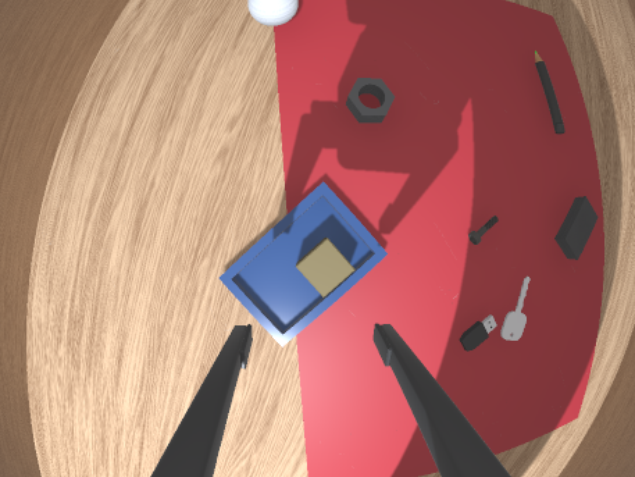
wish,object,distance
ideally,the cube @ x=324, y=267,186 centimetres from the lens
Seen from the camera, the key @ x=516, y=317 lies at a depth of 23 centimetres.
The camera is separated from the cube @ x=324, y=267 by 20 centimetres.
